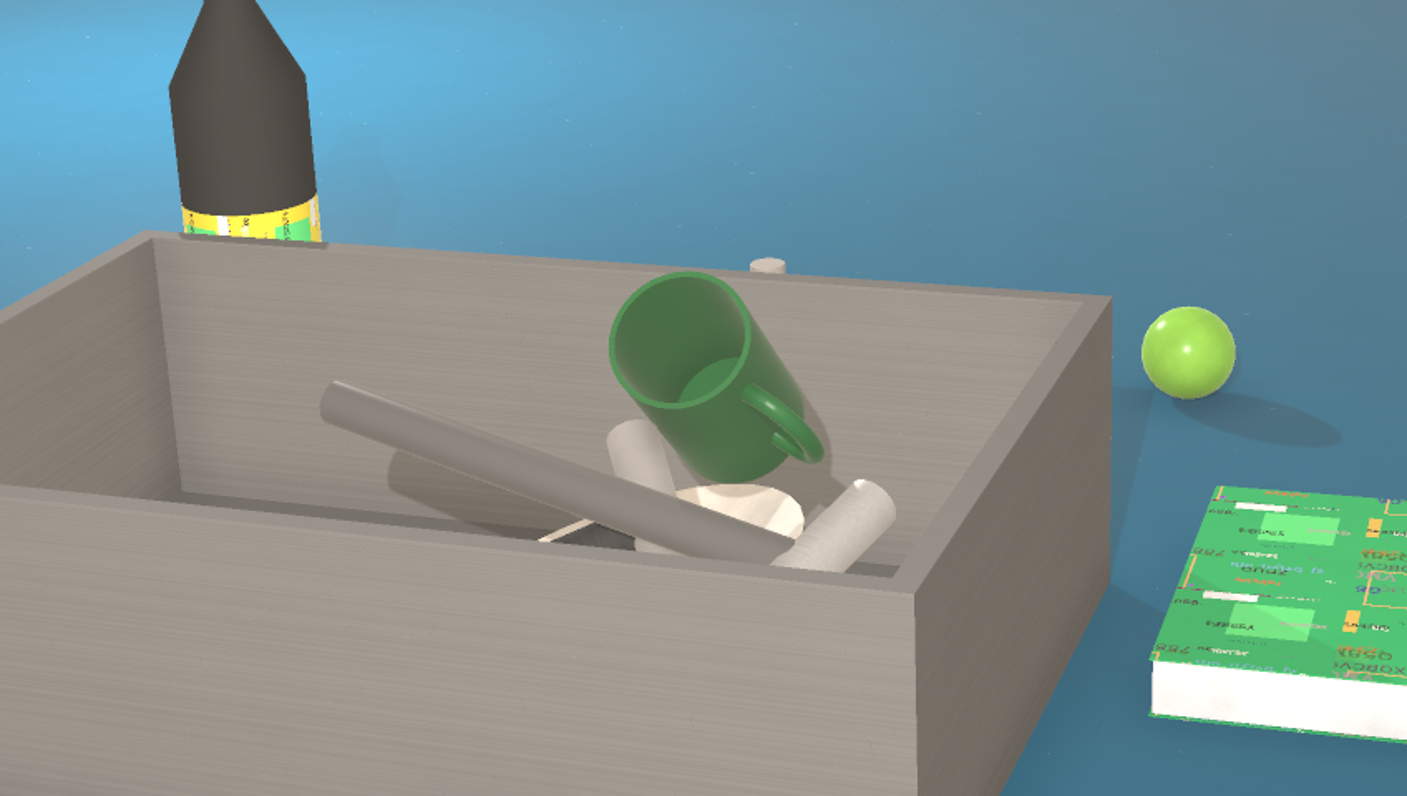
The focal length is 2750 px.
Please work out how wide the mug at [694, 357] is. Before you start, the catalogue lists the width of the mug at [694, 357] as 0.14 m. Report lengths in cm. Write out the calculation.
Physical size = 14.0 cm (your figure)
There's nothing to calculate: the width is 14.0 cm.
